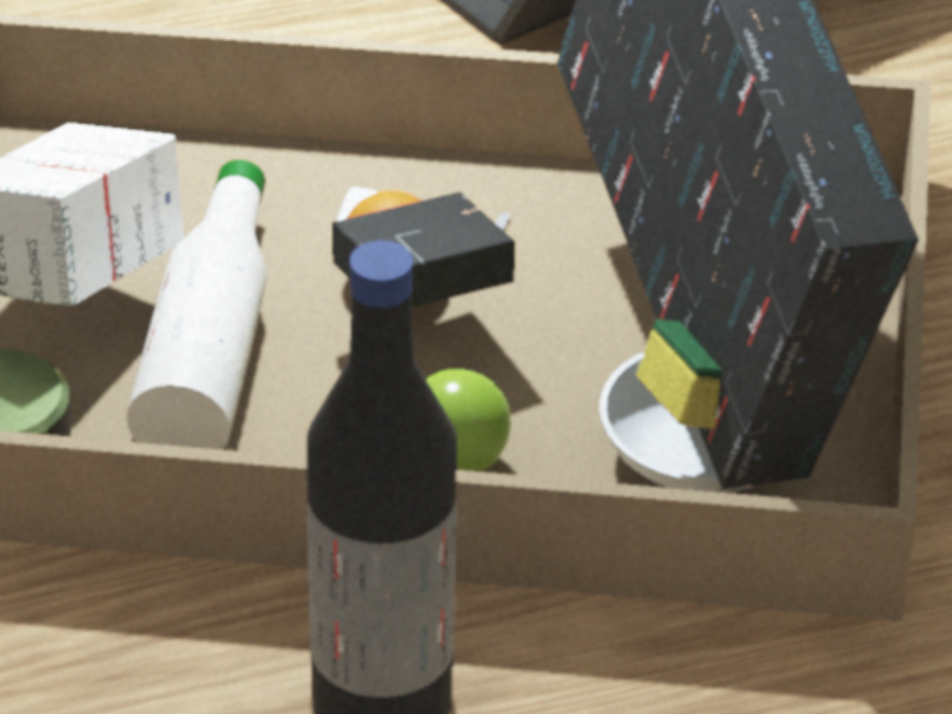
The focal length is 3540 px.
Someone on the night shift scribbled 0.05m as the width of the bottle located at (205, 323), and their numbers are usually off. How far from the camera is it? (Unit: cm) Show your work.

True size ≈ 5.8 cm
Opposite edges: (160, 293), (257, 317)
Size in the image = √((257 − 160)² + (317 − 293)²) = 100 px
Depth = focal length × true size ÷ size in the image = 3540 × 5.8 ÷ 100 = 205.3 cm
